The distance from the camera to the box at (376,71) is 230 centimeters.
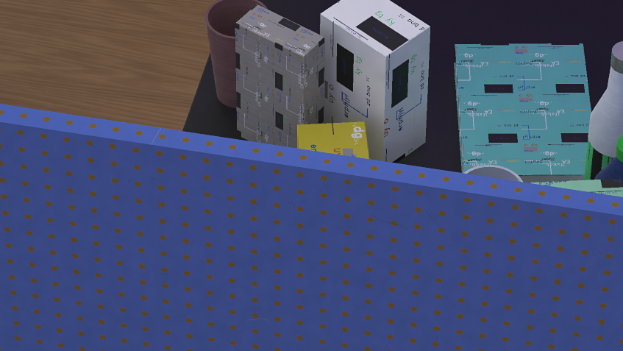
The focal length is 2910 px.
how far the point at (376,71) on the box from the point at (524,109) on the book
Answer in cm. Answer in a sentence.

The vector from the point at (376,71) on the box to the point at (524,109) on the book has a length of 16 centimeters.

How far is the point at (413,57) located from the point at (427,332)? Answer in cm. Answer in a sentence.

A straight line from the point at (413,57) to the point at (427,332) would be 53 centimeters long.

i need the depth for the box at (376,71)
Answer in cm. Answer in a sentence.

The range from the camera to the box at (376,71) is 230 centimeters.

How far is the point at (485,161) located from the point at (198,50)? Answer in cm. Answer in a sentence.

The straight-line distance between the point at (485,161) and the point at (198,50) is 121 centimeters.

